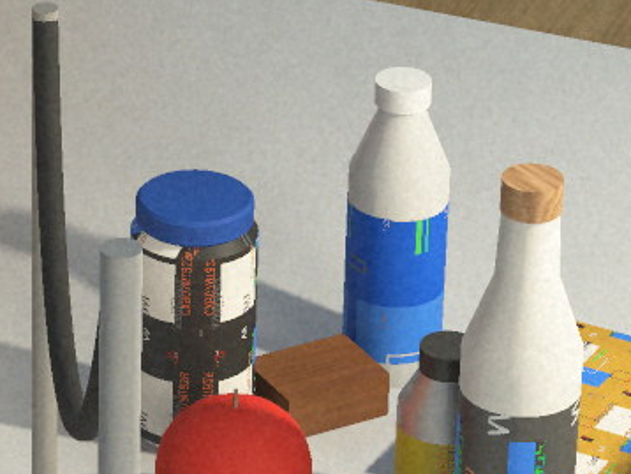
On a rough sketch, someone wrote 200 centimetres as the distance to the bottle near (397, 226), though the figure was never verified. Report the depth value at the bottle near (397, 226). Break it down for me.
True size ≈ 17.8 cm
Opposite edges: (390, 386), (403, 68)
Size in pixels = sqrt((403 - 390)^2 + (386 - 68)^2) = 318 px
Focal length ≈ 4620 px
Distance = focal length * true size / size in pixels = 4620 * 17.8 / 318 = 258.6 cm
